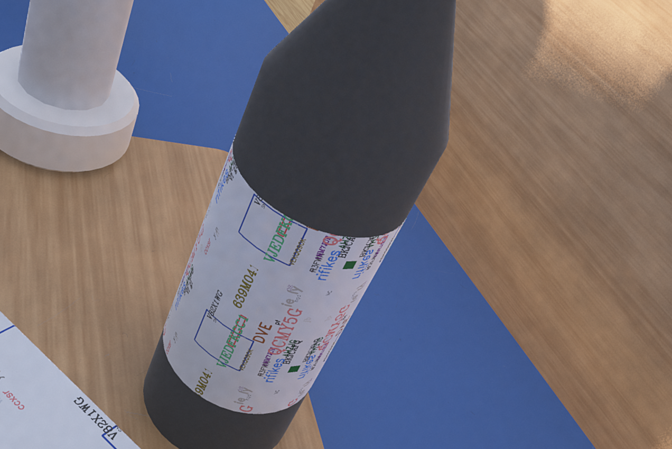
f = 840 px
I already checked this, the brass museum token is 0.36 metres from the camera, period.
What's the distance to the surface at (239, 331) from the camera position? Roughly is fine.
I'd say 0.34 metres.

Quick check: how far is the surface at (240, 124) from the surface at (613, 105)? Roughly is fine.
Around 0.36 metres.

